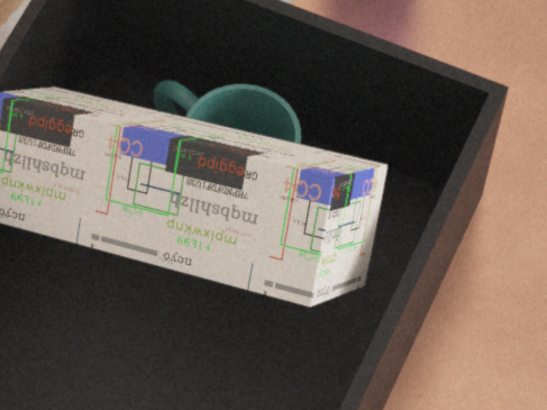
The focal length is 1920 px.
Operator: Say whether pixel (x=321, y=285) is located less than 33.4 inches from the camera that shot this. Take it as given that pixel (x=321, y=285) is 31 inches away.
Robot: yes
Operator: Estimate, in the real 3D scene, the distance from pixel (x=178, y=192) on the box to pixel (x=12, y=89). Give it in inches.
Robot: 4.5
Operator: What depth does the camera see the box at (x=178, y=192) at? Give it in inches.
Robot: 31.6
